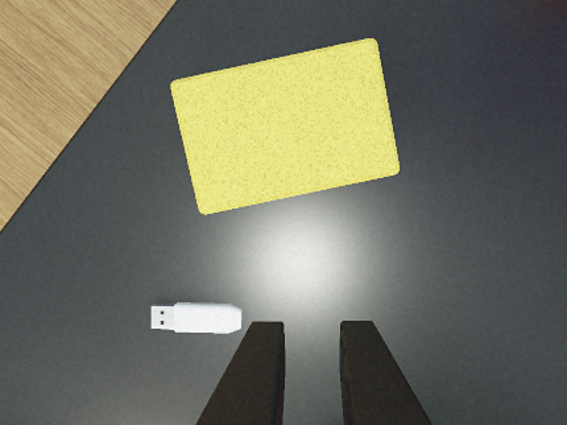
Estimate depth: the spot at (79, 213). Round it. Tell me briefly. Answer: Roughly 11 inches from the viewpoint.
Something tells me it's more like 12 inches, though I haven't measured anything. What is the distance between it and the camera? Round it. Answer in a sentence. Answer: I'd say 11 inches.
